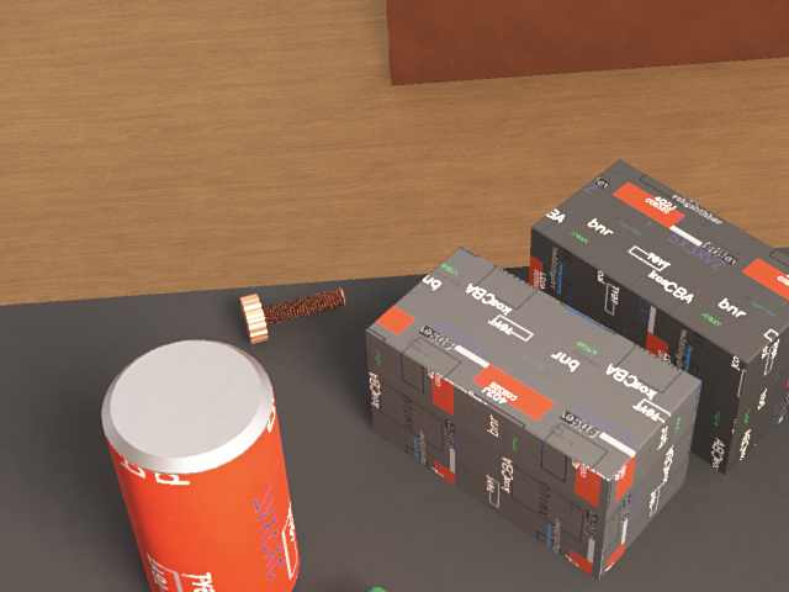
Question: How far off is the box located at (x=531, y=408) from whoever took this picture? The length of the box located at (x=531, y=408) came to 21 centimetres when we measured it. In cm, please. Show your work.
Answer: Physical size ≈ 21.0 cm (as stated)
Endpoints: (390, 309), (672, 495)
Size in pixels = √((672 - 390)² + (495 - 309)²) = 338 px
Focal length ≈ 1490 px
Depth = focal length · physical size / size in pixels = 1490 · 21.0 / 338 = 92.6 cm
